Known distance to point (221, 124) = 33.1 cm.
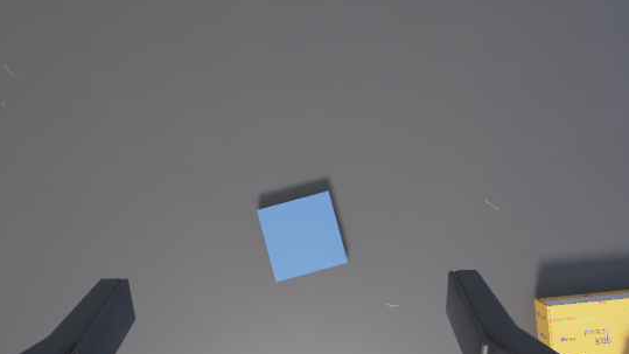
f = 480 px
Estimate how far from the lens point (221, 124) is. 33.1 cm
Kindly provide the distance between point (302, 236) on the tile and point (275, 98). 9.6 cm
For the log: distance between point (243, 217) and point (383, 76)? 13.7 cm
